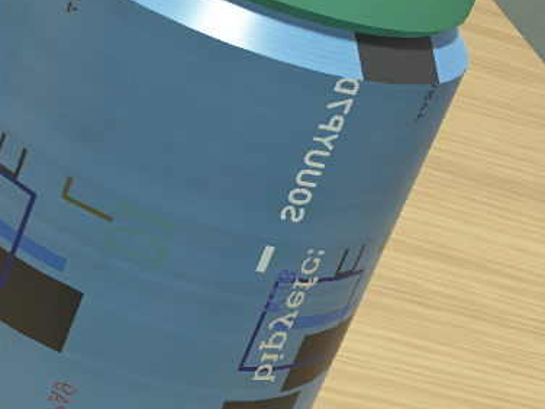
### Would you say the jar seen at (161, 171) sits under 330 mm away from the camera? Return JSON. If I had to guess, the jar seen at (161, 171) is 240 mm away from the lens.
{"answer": true}

